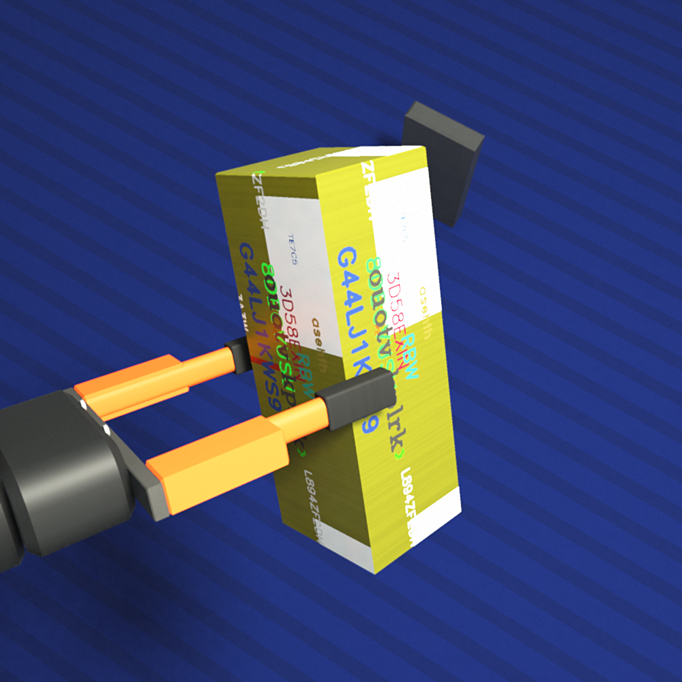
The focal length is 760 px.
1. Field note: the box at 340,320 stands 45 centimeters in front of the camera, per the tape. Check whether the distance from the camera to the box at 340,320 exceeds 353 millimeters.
yes
